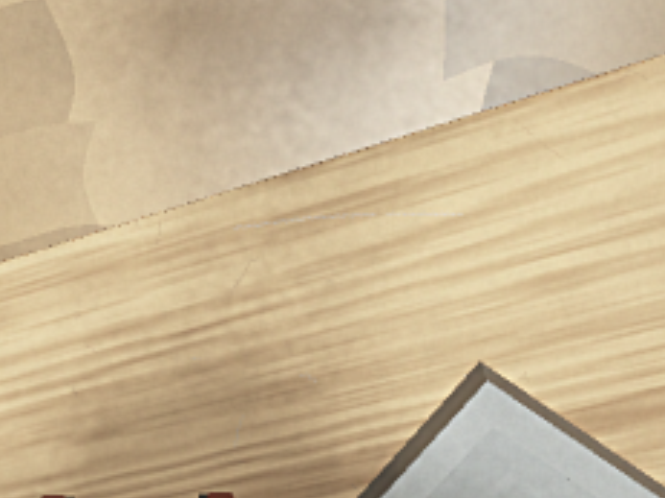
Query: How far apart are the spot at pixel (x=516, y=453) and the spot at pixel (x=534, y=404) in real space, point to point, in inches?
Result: 0.6 inches
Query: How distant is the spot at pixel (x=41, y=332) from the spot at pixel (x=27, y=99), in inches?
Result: 2.2 inches
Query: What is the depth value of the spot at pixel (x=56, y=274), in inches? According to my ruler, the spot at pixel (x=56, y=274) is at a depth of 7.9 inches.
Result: 7.9 inches
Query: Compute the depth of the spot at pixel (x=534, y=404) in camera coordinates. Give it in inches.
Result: 8 inches
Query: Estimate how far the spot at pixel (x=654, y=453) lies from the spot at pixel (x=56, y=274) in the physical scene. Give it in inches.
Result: 5.7 inches
